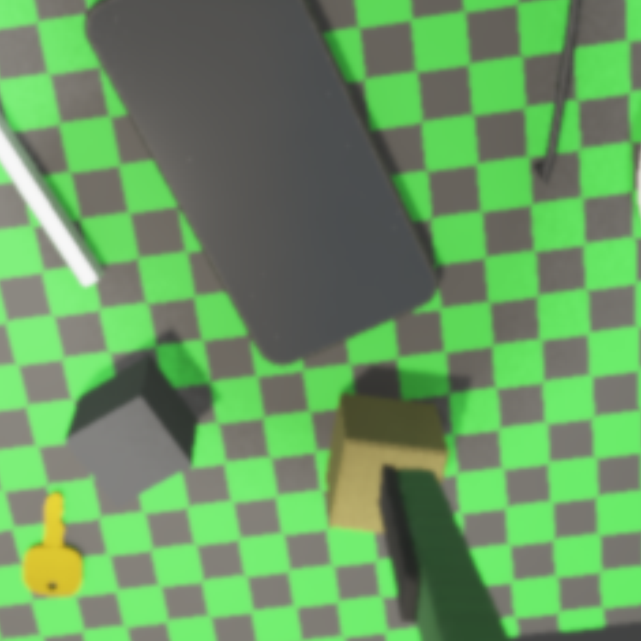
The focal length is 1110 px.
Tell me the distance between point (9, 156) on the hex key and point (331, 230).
around 10.9 cm
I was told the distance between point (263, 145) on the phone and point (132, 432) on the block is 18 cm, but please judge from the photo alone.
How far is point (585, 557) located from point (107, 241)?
around 22 cm
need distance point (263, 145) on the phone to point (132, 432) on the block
around 10.6 cm
